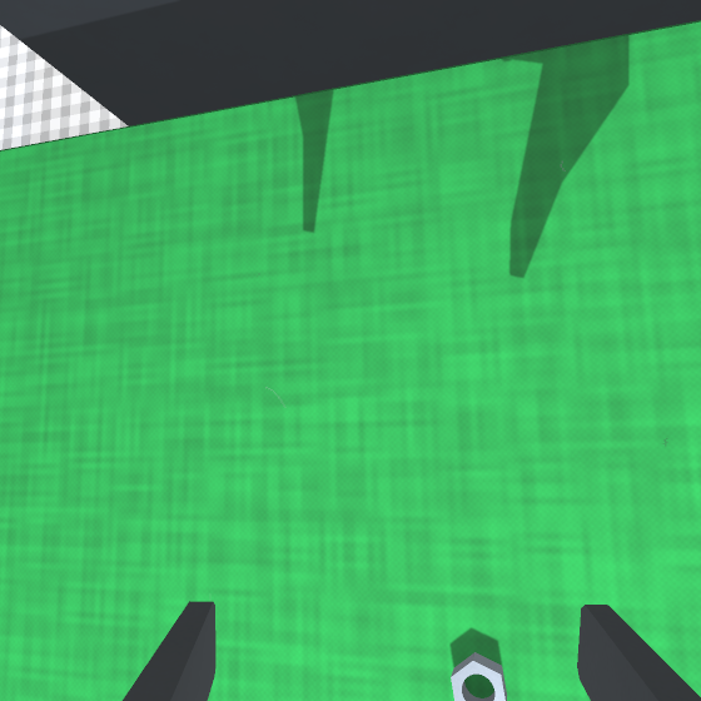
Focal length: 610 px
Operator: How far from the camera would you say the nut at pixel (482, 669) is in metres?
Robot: 0.194 m
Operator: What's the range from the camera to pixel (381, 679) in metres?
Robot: 0.211 m
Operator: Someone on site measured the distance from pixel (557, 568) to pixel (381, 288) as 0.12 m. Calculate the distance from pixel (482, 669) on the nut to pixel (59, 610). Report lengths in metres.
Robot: 0.178 m
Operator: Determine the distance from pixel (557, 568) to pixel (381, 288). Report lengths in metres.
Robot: 0.12 m
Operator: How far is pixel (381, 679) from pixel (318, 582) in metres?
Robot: 0.04 m
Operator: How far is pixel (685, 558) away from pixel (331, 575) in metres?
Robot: 0.122 m
